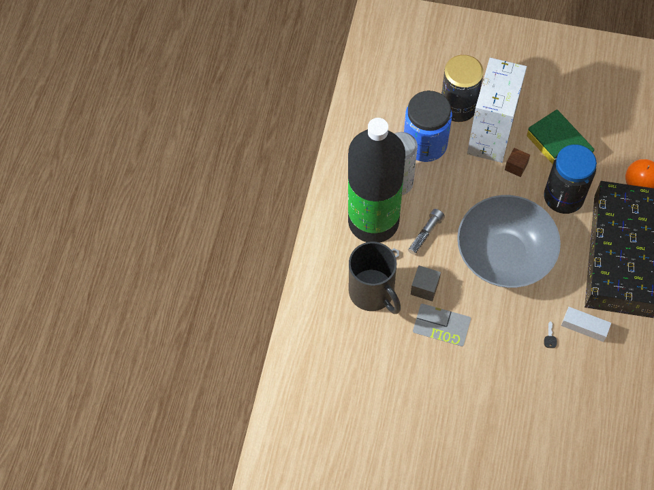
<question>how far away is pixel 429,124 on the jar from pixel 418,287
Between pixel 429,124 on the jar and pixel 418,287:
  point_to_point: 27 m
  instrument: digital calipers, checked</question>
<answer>That 27 m doesn't fit this picture. I'd estimate 27 cm.</answer>
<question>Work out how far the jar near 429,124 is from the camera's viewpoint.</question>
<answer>about 195 cm</answer>
